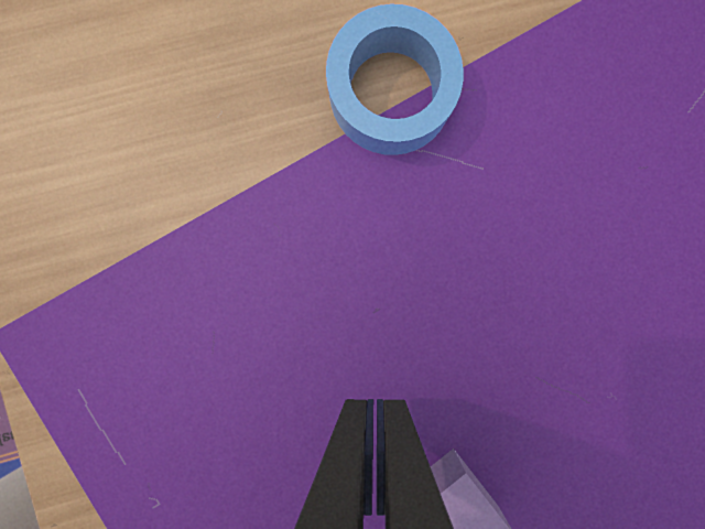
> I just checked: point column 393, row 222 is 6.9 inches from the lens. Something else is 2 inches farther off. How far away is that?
That comes to 8.9 inches.
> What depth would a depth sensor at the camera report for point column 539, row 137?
The camera is 6.9 inches from point column 539, row 137.
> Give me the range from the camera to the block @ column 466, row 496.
6 inches.
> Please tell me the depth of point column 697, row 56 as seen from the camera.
That's 6.8 inches.
